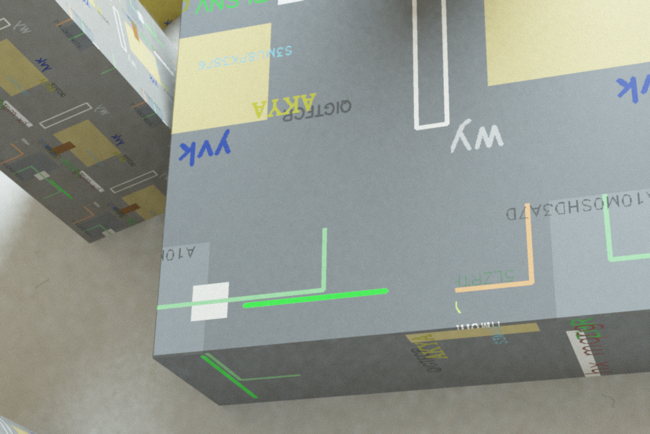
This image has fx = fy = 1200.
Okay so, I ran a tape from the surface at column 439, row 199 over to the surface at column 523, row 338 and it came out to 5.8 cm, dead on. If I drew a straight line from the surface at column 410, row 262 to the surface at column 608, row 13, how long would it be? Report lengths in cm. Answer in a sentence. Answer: I get 11.9 cm.
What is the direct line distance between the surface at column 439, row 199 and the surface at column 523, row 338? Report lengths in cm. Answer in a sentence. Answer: It comes to 5.8 cm.
